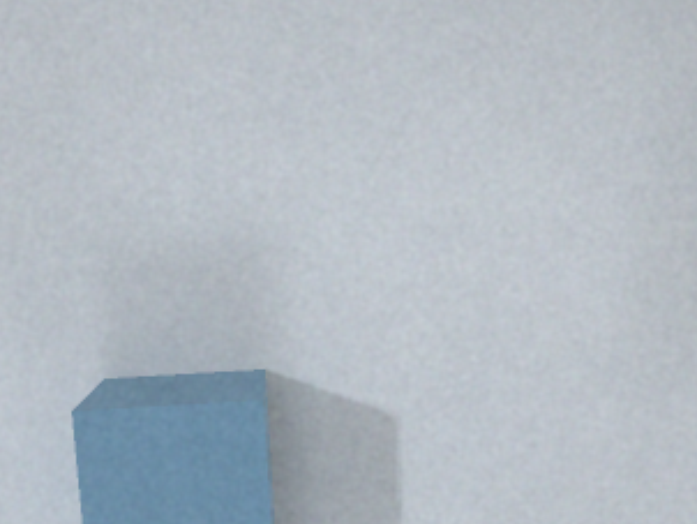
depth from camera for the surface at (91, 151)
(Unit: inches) Depth: 7.7 inches.
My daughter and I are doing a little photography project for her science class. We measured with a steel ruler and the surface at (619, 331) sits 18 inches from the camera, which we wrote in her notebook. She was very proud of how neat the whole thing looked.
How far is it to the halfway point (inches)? Going by the figure you gave, it's 9 inches.
